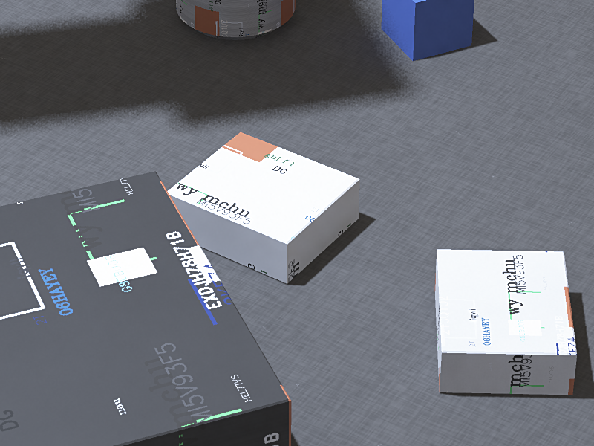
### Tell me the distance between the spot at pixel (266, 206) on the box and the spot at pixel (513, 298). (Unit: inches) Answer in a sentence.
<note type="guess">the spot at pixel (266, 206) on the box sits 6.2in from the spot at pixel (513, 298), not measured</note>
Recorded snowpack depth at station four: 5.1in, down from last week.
Measured in 3D, the distance from the spot at pixel (266, 206) on the box to the spot at pixel (513, 298) is 6.1in.

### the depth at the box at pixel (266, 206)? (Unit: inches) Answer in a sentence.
The range from the camera to the box at pixel (266, 206) is 45.4in.

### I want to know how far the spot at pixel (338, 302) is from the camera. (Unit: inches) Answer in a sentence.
Relative to the camera, the spot at pixel (338, 302) sits at a depth of 44.6in.

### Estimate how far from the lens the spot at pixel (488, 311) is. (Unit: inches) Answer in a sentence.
The spot at pixel (488, 311) is at a depth of 42.5in.

